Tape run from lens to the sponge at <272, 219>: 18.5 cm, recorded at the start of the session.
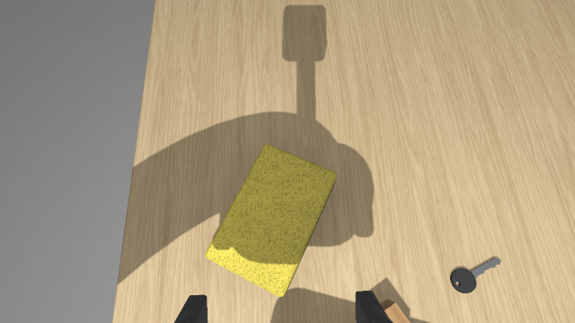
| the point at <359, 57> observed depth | 24.3 cm. |
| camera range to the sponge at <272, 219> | 18.5 cm. |
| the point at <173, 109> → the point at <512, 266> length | 25.6 cm. |
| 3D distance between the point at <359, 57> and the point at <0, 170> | 121.3 cm. |
